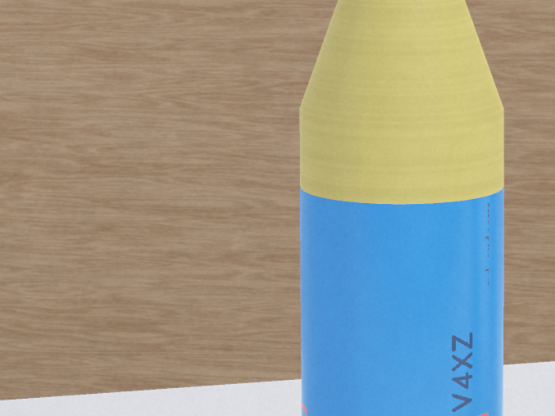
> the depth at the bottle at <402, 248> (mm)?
1038
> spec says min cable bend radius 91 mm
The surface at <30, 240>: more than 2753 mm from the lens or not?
yes
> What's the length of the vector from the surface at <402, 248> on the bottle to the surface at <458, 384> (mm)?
45
